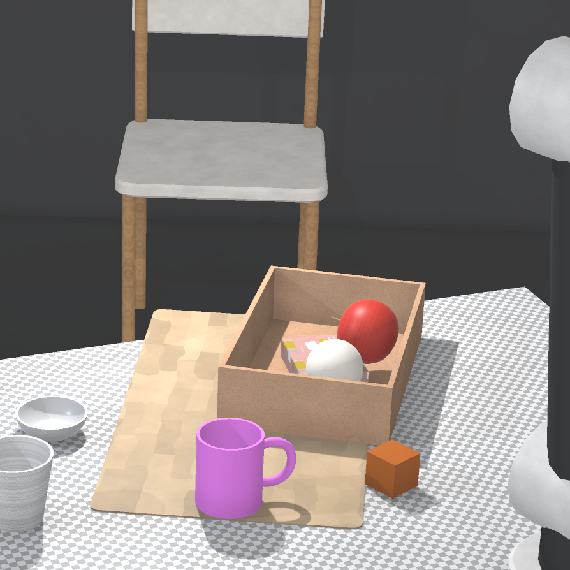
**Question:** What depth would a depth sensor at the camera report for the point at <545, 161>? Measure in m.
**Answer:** about 4.75 m

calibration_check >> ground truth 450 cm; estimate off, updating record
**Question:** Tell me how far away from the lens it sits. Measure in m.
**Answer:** 4.5 m

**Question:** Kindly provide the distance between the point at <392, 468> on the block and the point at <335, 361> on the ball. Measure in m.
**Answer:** about 0.18 m

